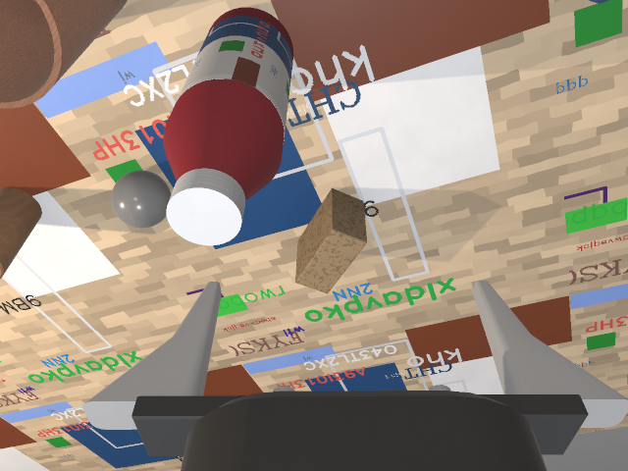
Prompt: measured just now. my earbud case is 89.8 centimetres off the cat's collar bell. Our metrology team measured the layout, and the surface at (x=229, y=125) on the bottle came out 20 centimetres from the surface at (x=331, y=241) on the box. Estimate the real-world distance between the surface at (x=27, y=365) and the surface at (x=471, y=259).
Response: about 58.4 centimetres

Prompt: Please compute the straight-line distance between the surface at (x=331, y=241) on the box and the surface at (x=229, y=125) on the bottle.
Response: 20 centimetres

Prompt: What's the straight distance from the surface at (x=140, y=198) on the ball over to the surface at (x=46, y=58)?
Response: about 13.8 centimetres

